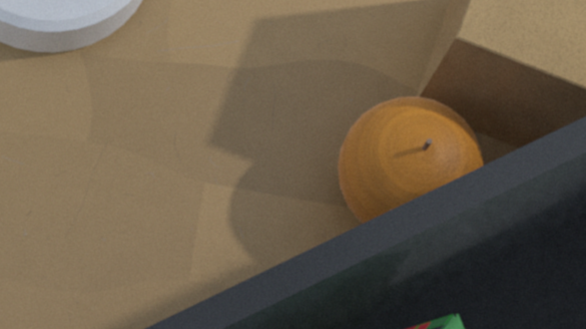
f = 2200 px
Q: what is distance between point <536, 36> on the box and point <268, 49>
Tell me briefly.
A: Just about 145 mm.
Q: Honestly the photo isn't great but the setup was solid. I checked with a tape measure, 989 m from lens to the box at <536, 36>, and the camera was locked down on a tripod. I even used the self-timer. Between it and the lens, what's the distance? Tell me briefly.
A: Roughly 989 mm. The 989 m figure must have the wrong number or unit.
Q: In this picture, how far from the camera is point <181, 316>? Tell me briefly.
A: I'd say 846 mm.
